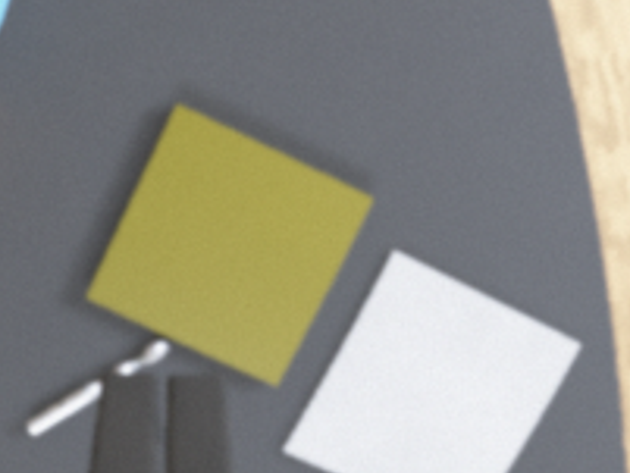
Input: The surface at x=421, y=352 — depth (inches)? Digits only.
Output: 13.3
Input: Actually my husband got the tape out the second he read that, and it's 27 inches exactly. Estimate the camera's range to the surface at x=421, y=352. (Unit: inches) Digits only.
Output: 27
